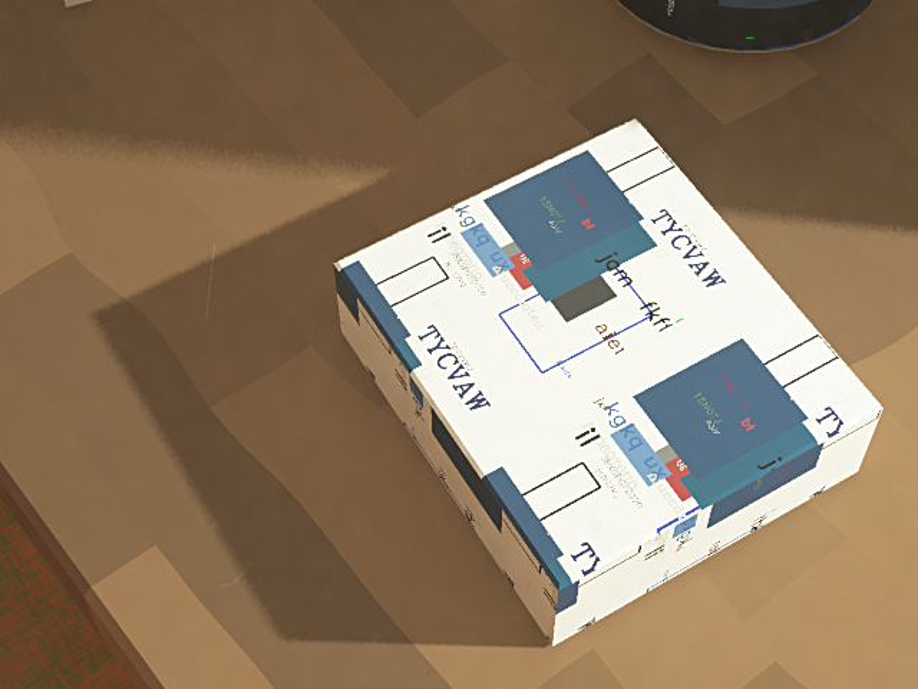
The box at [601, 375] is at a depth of 326 mm.
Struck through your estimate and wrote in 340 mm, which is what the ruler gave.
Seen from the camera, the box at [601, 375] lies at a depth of 340 mm.
